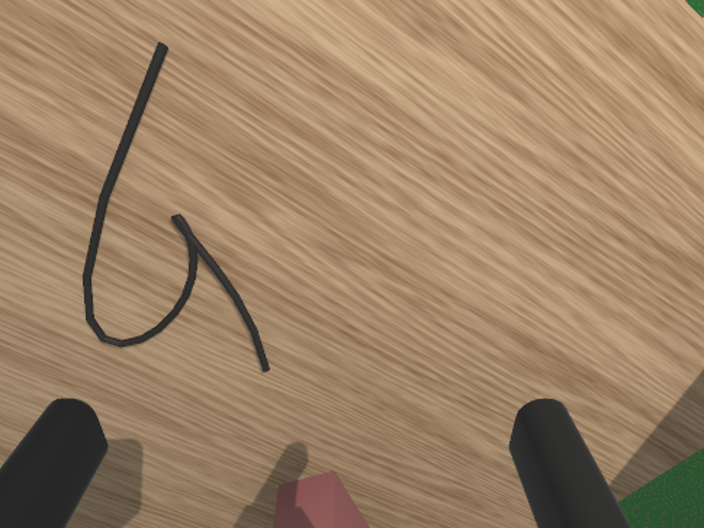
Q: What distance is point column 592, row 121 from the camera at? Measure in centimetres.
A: 19.1
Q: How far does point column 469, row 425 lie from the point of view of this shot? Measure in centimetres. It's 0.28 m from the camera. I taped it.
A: 28
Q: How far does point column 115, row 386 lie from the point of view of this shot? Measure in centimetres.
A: 26.2
